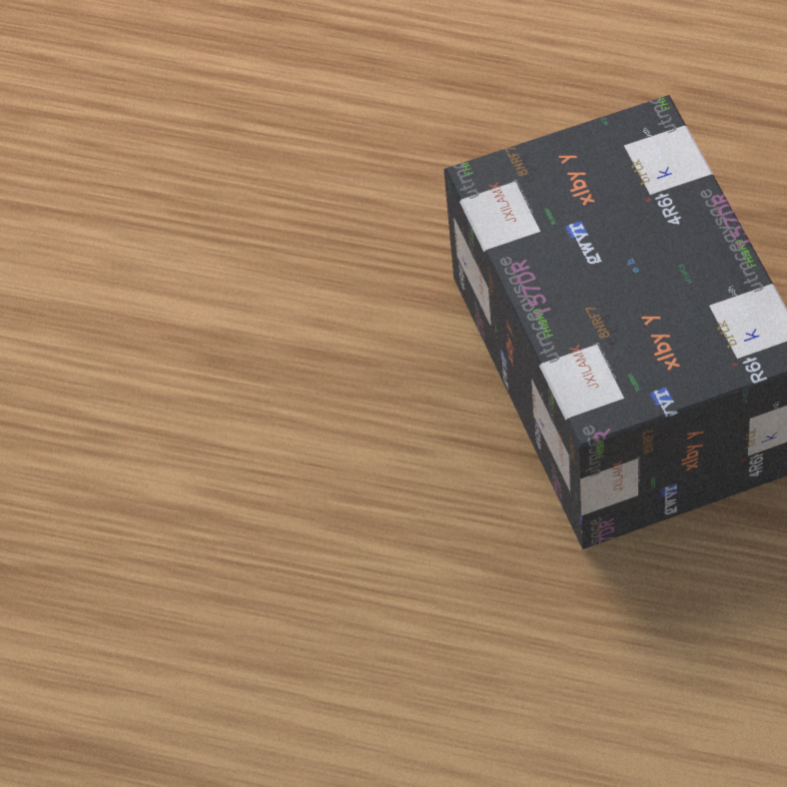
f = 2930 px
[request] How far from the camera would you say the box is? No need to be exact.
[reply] I'd estimate 36in.
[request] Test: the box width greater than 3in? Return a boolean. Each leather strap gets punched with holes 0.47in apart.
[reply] true
